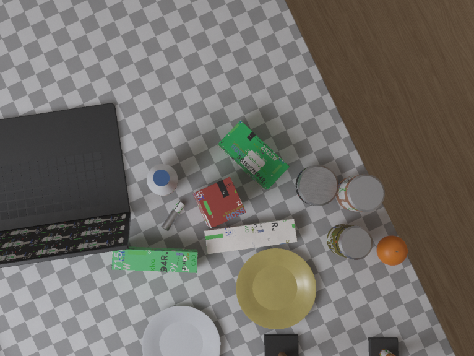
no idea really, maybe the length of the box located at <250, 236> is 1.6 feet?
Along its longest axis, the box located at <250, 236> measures 0.6 feet.
